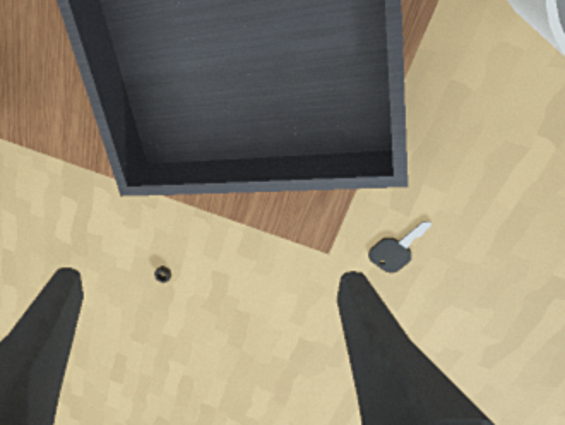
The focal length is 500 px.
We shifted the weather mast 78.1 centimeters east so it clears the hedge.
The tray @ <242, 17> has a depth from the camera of 29.3 centimeters.
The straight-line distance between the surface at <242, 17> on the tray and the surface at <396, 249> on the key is 18.9 centimeters.
